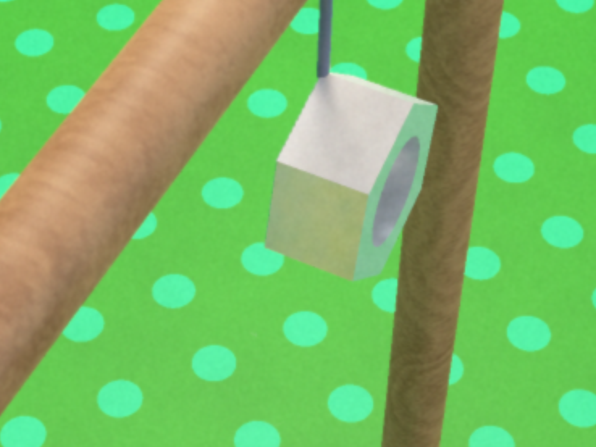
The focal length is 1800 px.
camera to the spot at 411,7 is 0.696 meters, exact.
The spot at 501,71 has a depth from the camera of 0.674 meters.
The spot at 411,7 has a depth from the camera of 0.696 meters.
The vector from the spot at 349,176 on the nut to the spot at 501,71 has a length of 0.465 meters.
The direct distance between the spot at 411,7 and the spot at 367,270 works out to 0.476 meters.
